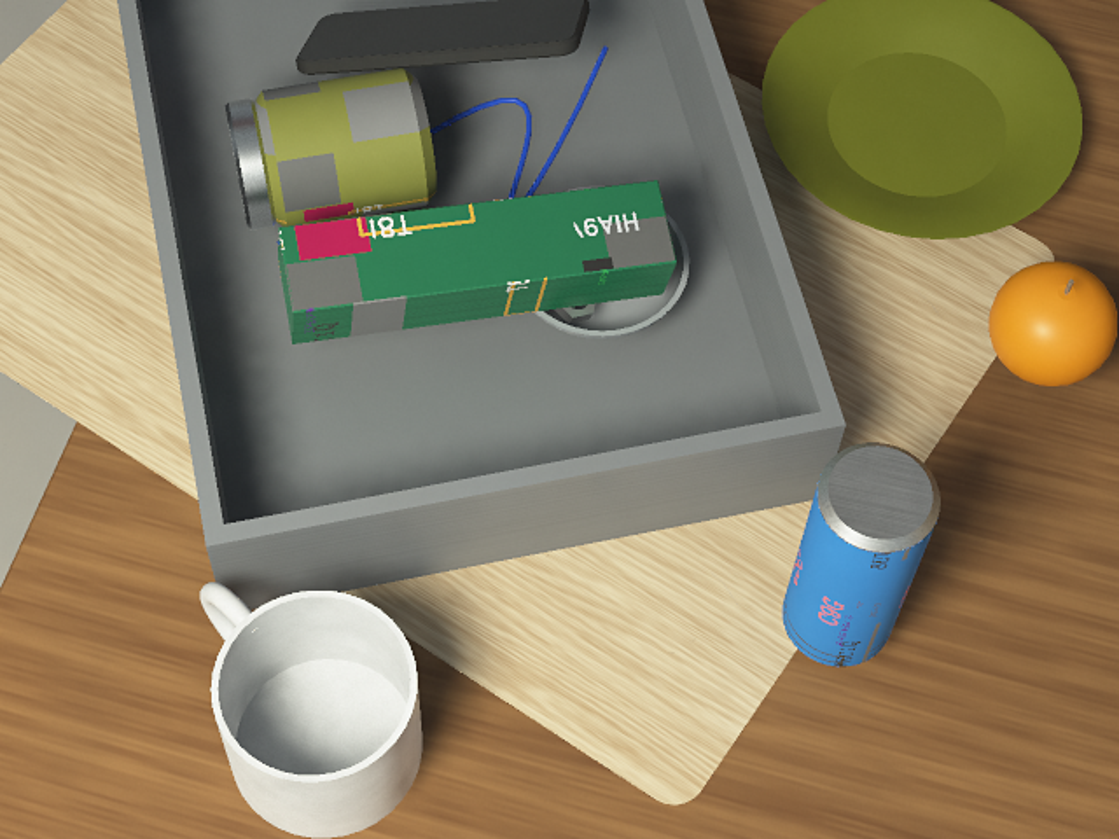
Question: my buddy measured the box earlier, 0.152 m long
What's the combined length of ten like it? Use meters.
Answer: 1.52

